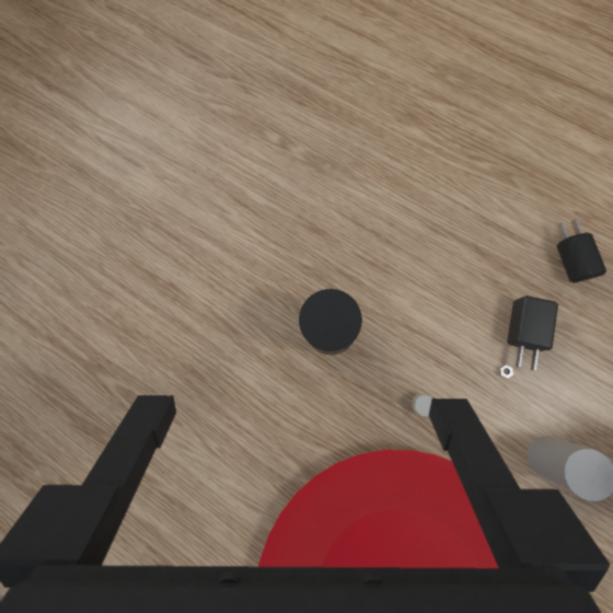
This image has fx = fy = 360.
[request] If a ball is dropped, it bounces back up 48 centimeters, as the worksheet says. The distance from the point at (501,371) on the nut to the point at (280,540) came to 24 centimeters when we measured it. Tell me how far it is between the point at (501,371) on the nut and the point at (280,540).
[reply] 24 centimeters
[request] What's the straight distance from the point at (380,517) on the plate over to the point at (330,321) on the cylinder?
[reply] 18.2 centimeters
